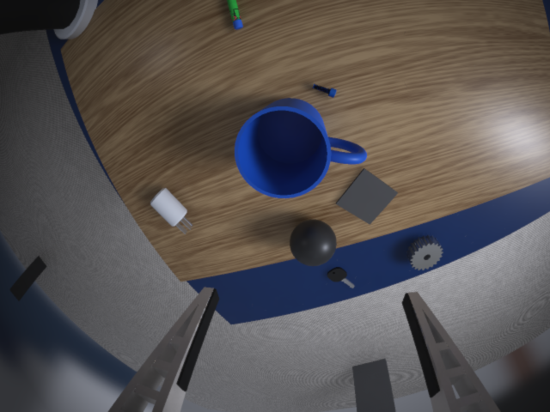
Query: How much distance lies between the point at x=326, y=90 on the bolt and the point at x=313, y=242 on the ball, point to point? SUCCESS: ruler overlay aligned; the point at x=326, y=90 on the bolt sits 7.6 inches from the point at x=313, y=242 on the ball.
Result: 7.6 inches
